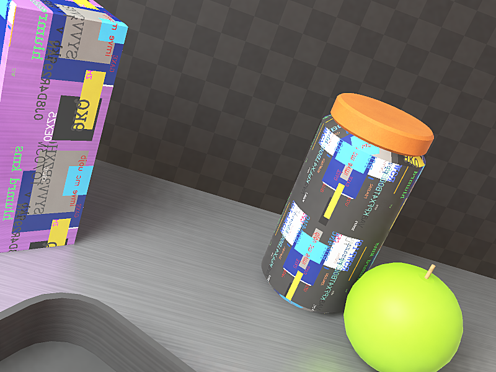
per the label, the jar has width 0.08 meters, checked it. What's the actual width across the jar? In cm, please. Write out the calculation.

Physical size = 8.0 cm, as given
So the width is 8.0 cm.
